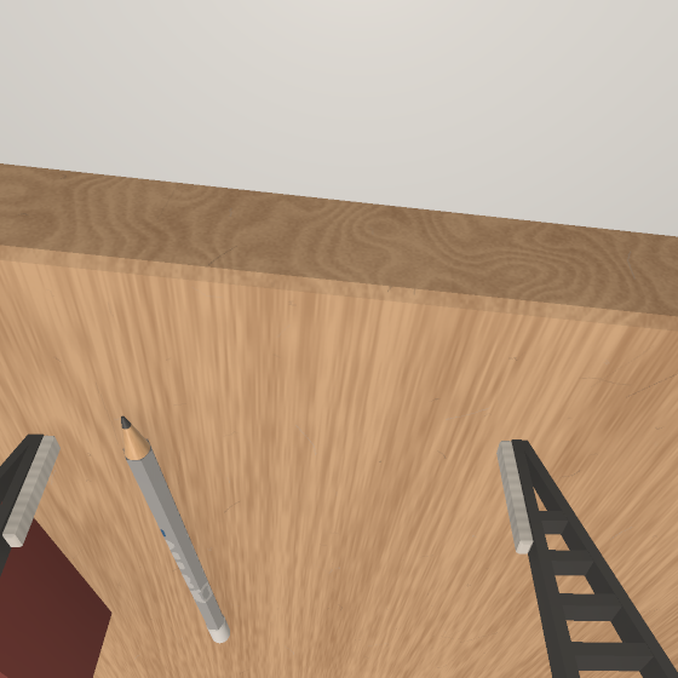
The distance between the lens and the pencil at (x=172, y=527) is 18.3cm.
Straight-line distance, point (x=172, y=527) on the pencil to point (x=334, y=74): 64.8cm.
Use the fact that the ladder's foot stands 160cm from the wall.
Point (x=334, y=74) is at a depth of 72.6cm.
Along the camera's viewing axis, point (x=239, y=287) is 12.2cm out.
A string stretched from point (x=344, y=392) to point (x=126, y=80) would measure 72.2cm.
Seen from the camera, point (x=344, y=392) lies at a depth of 14.4cm.
